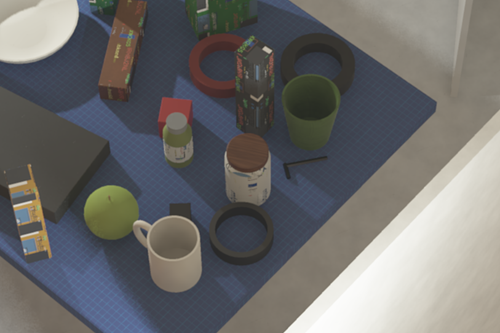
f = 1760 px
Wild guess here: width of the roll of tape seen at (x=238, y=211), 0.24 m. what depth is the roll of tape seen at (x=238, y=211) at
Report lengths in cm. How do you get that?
Real span ≈ 9.2 cm
Endpoints: (209, 233), (273, 233)
Span in pixels = 273 - 209 = 64 px
Distance = focal length * real span / span in pixels = 1760 * 9.2 / 64 = 253.0 cm
